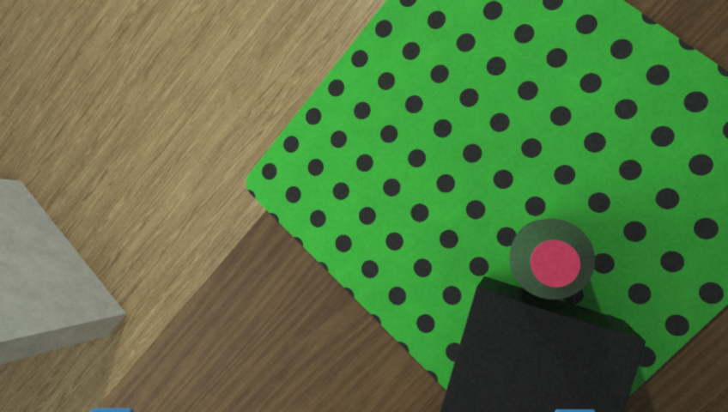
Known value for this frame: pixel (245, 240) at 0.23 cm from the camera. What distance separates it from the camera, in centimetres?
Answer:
Roughly 58 cm. The 0.23 cm figure must have the wrong number or unit.
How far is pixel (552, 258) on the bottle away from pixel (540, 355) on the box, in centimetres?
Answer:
10.7 cm
